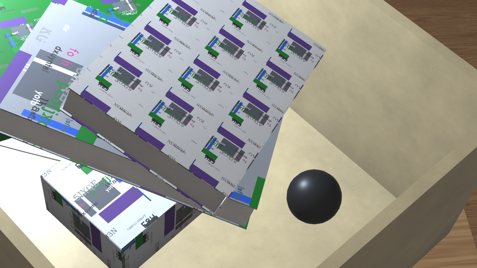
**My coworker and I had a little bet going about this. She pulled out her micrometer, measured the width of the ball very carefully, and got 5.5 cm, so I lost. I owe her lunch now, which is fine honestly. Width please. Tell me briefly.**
Based on your figure, 5.5 cm.

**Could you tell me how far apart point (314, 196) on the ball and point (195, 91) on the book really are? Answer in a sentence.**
It comes to 20.4 cm.

